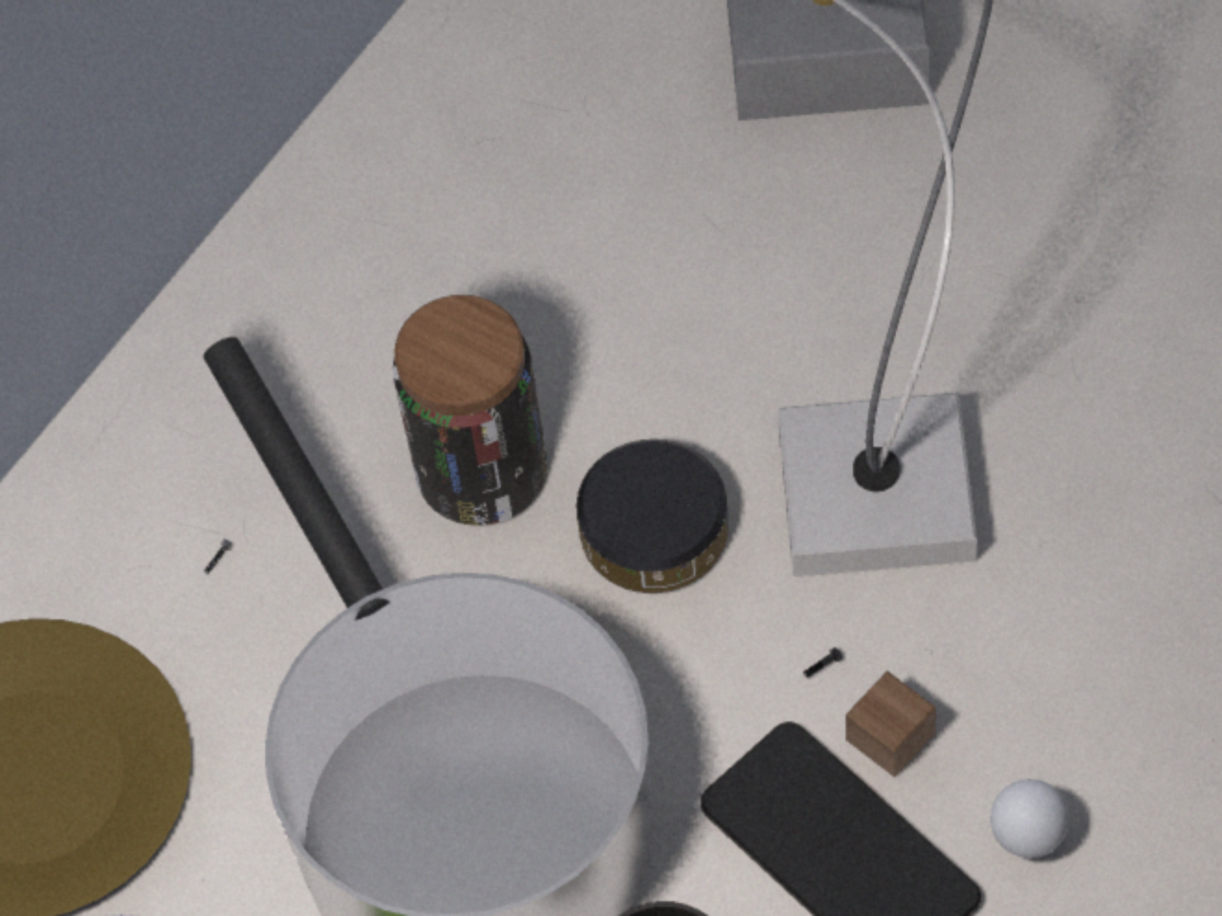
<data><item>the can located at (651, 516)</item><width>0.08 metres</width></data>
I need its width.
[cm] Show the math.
Physical size: about 8.0 cm (your figure)
Answer: 8.0 cm
